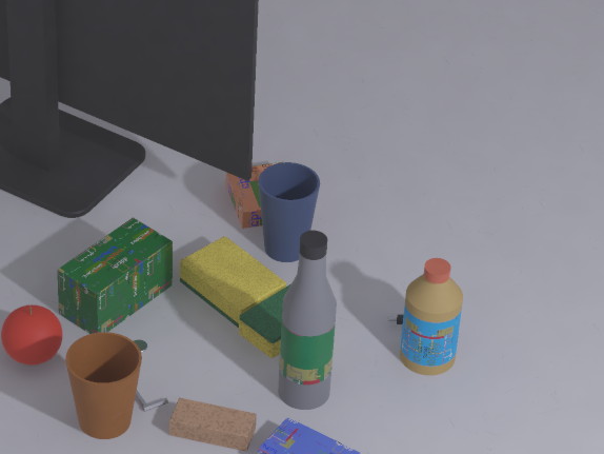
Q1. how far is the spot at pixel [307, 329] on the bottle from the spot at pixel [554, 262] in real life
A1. 1.4 ft

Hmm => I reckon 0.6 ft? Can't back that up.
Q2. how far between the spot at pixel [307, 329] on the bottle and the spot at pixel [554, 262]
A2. 1.4 ft

